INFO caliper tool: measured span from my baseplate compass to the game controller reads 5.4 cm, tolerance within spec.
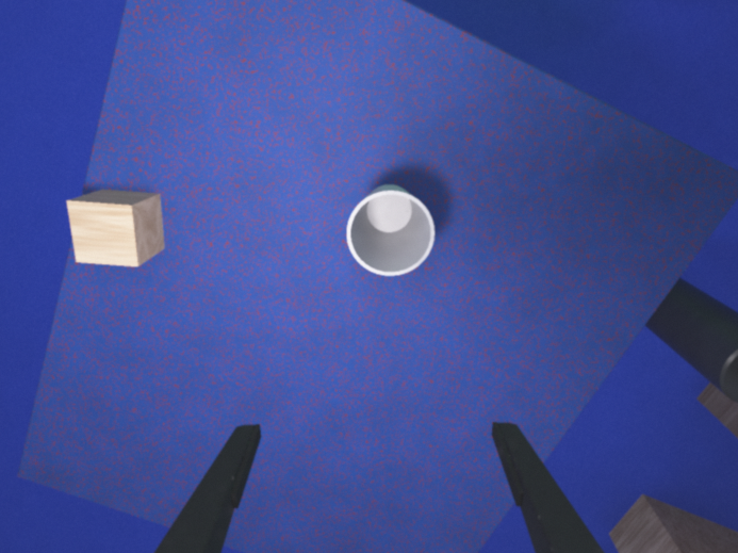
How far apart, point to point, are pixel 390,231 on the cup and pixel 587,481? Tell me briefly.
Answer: They're about 140 cm apart.
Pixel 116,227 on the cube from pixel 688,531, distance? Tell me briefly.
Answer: Just about 177 cm.
